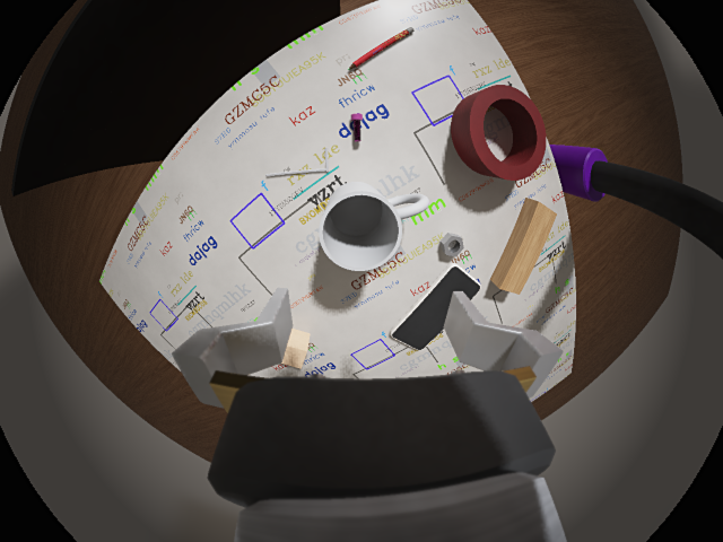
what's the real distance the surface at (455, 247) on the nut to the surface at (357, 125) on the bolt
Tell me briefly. It's about 18.8 centimeters.
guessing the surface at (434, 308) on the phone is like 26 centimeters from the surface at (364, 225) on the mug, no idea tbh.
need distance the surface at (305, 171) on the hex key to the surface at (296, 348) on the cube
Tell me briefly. ~22.3 centimeters
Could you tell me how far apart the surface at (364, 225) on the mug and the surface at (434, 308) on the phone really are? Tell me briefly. Estimated: 15.4 centimeters.
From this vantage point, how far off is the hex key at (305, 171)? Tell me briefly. About 24.8 centimeters.
